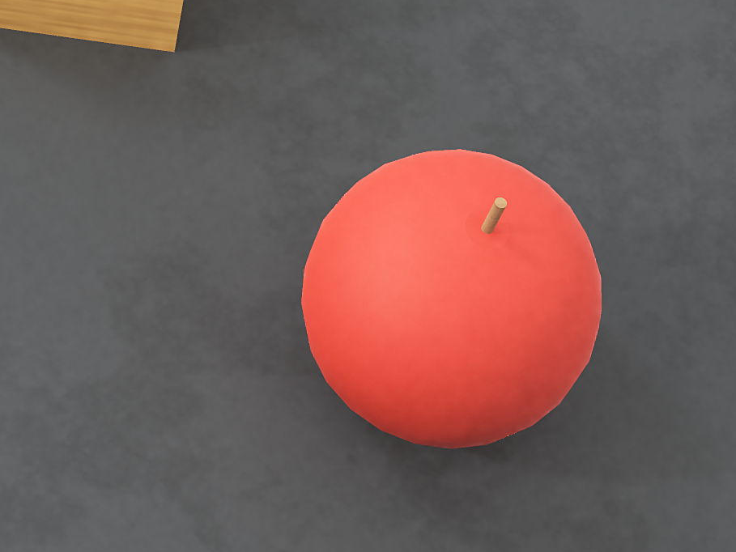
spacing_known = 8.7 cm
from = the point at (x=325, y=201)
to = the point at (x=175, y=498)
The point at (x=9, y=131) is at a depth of 40 cm.
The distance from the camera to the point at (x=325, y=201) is 40.8 cm.
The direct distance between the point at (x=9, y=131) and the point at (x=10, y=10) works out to 3.2 cm.
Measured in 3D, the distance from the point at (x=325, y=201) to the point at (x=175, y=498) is 8.7 cm.
